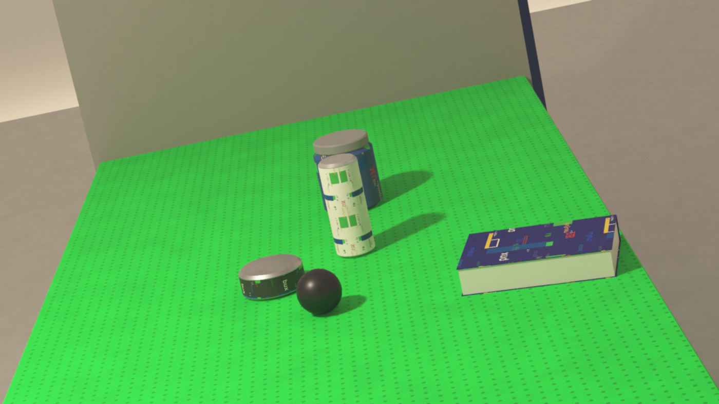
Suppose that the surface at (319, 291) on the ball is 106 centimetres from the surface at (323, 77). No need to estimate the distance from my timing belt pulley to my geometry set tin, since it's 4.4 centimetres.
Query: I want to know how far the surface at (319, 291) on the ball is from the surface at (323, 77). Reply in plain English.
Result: I get 106 centimetres.
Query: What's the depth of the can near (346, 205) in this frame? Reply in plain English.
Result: 232 centimetres.
